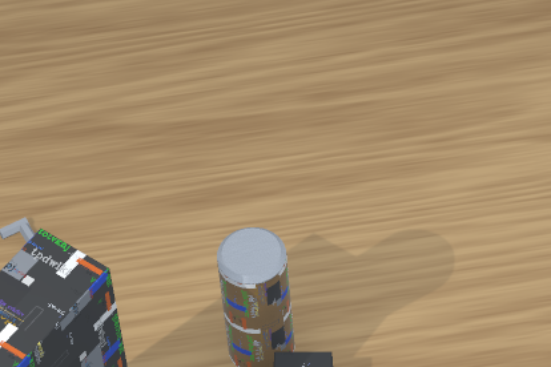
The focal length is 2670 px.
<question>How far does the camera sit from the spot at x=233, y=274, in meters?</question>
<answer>2.02</answer>
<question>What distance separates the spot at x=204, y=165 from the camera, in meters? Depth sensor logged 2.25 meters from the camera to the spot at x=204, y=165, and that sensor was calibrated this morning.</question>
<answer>2.25</answer>
